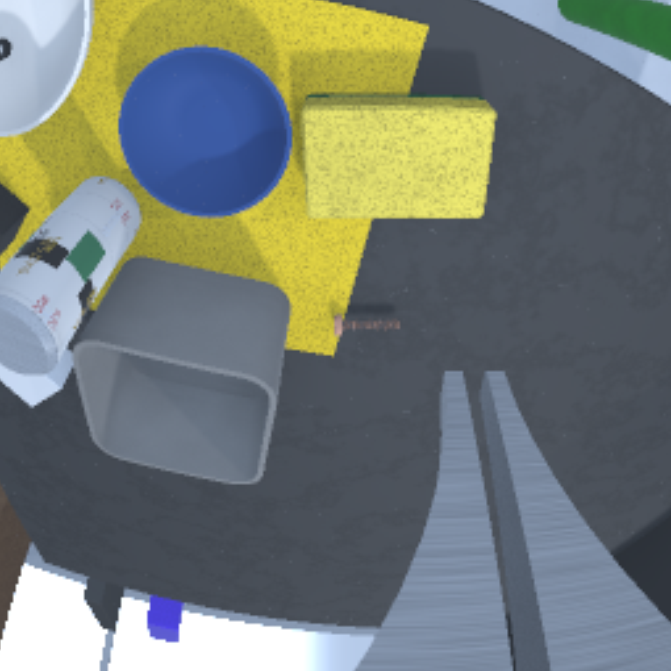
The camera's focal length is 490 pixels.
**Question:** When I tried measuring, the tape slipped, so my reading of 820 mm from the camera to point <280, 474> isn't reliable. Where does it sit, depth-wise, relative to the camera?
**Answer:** 521 mm

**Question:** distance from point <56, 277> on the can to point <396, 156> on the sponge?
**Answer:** 188 mm

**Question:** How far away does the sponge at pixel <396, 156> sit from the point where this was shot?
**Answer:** 249 mm

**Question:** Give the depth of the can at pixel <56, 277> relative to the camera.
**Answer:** 221 mm

